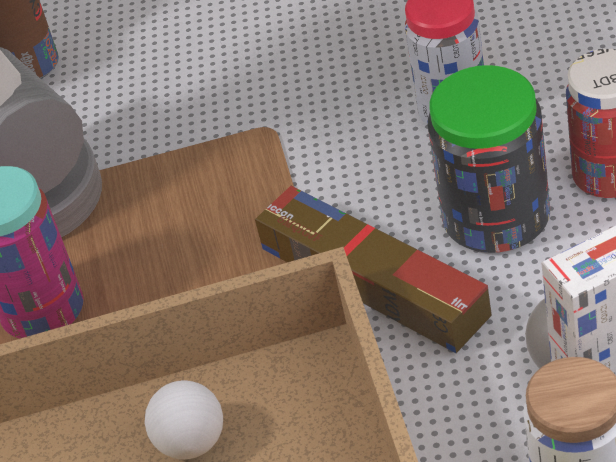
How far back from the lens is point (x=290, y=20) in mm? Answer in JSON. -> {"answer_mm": 1630}
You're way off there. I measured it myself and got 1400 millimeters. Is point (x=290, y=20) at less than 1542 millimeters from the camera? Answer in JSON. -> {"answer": true}
